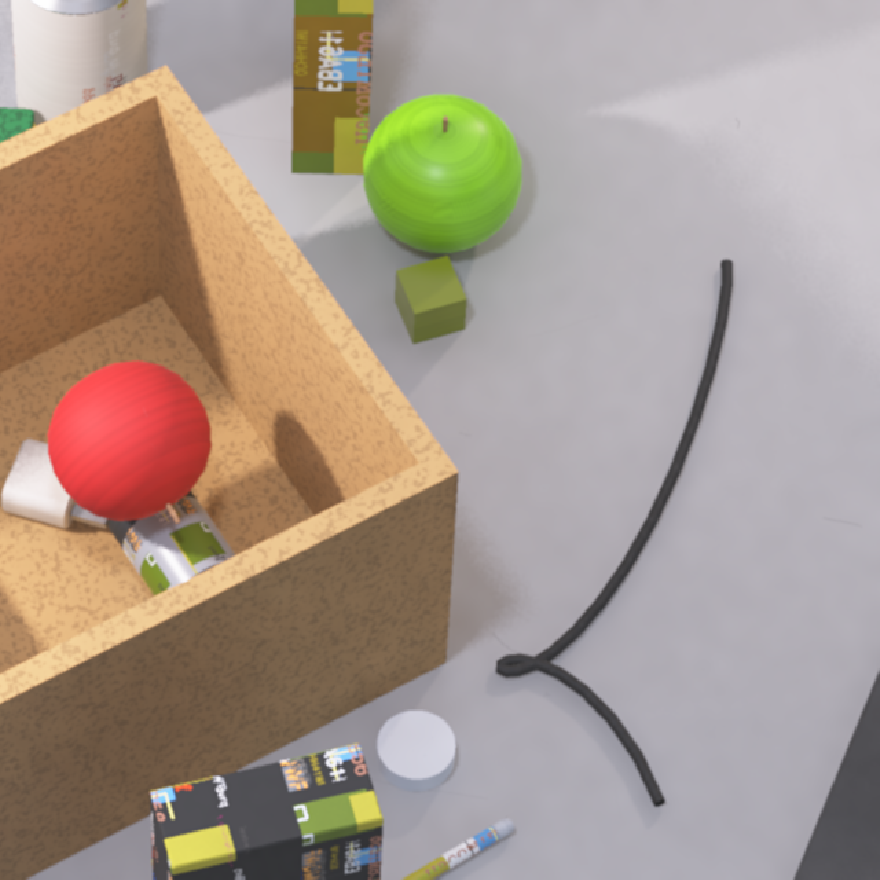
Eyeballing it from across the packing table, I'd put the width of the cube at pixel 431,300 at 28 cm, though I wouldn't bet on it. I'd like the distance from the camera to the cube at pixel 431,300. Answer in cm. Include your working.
Physical span: about 3.3 cm
Endpoints: (398, 309), (462, 290)
Span in the image = sqrt((462 - 398)^2 + (309 - 290)^2) = 67 px
Focal length: about 5380 px
Depth = focal length * physical span / span in the image = 5380 * 3.3 / 67 = 265.0 cm
